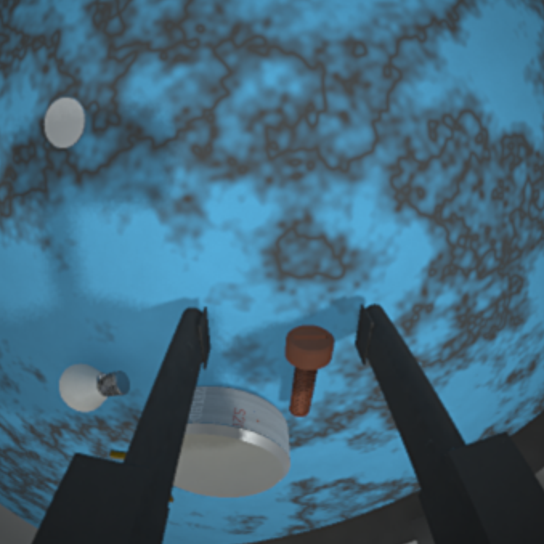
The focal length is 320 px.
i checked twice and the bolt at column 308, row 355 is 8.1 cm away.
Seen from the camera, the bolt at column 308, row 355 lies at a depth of 8.1 cm.
